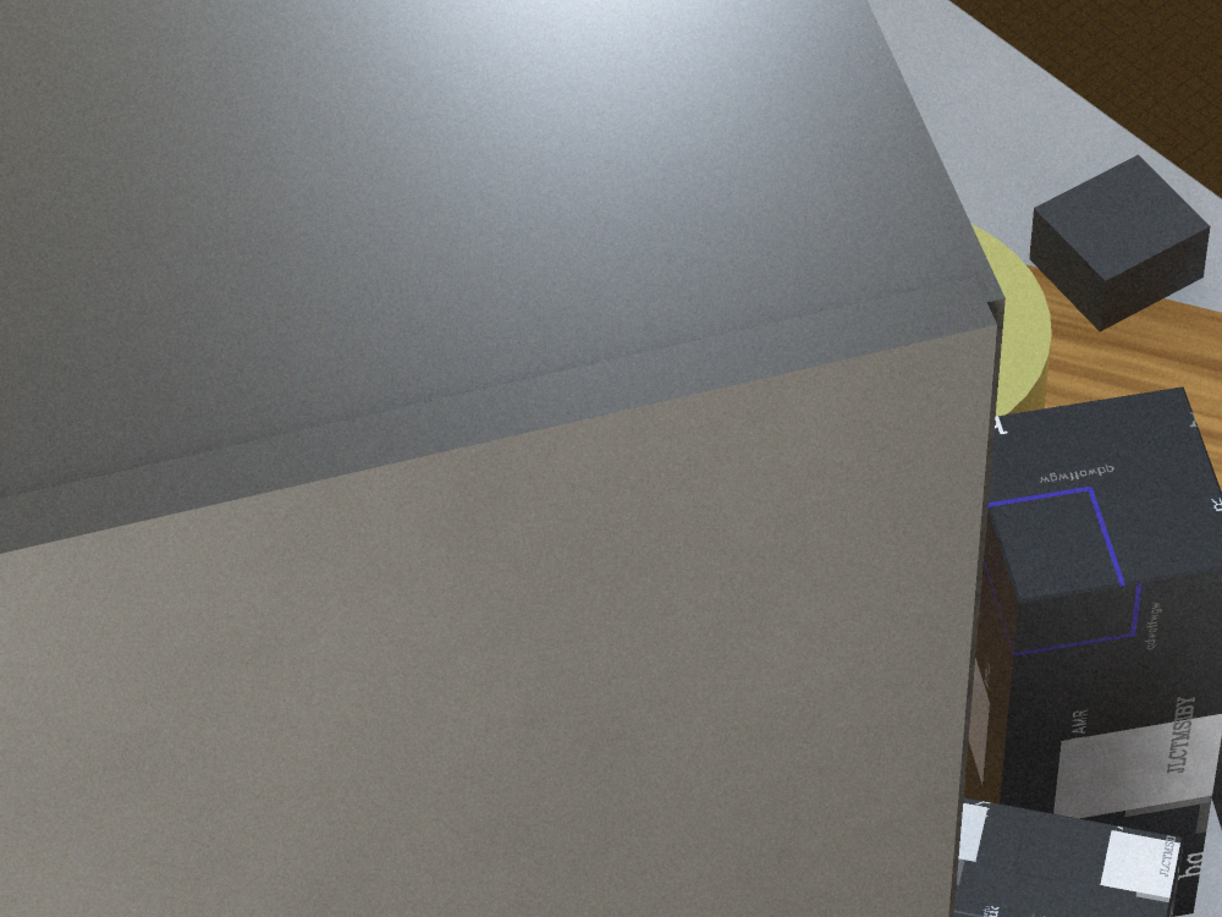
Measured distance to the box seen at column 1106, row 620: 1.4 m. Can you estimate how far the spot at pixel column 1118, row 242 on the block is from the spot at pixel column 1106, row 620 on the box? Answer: 0.3 m
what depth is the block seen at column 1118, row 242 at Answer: 1.7 m
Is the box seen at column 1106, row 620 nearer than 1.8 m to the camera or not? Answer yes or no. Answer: yes
